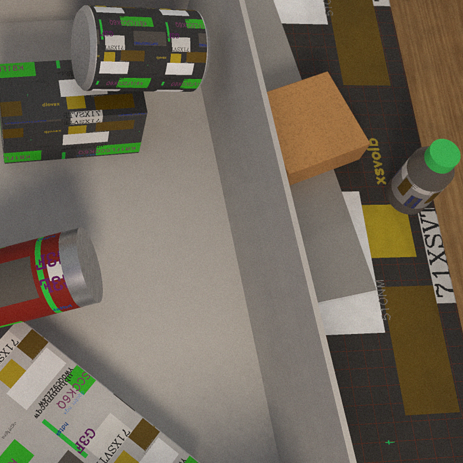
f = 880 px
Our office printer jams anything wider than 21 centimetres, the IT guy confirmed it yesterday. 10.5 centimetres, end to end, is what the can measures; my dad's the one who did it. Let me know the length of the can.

10.5 centimetres.

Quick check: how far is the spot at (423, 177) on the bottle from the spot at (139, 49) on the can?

25.1 centimetres.

